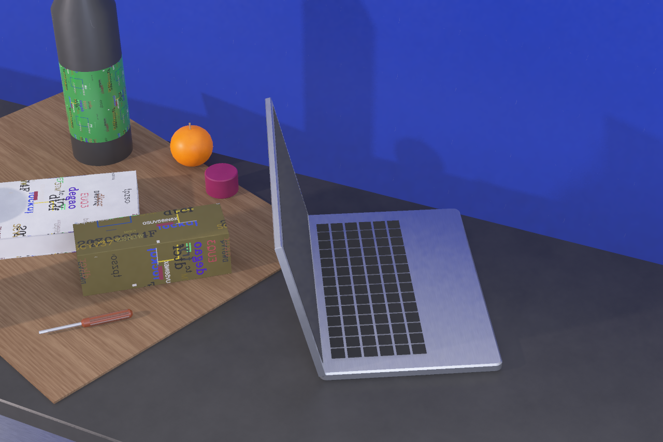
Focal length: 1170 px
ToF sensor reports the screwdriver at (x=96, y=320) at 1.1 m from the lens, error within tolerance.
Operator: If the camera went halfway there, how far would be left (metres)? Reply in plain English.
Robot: Going by the figure you gave, it's 0.55 m.
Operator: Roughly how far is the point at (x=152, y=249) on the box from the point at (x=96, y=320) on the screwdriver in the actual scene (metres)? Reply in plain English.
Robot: 0.09 m
